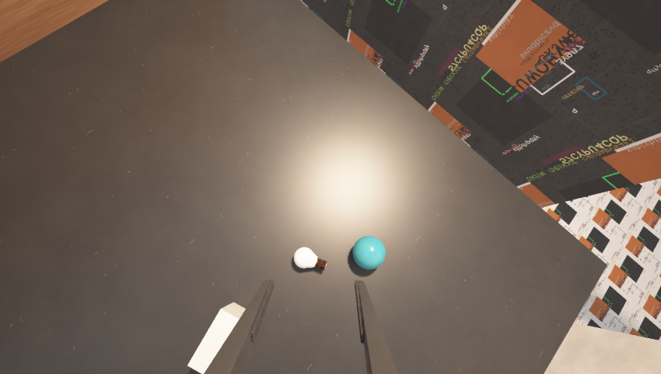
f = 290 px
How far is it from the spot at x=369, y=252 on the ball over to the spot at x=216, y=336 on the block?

approx 191 millimeters

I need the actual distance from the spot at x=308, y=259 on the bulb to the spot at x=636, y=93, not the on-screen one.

About 545 millimeters, straight-line.

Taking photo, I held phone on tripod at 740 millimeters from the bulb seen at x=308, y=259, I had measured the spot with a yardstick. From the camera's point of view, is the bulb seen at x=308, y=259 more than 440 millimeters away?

Yes

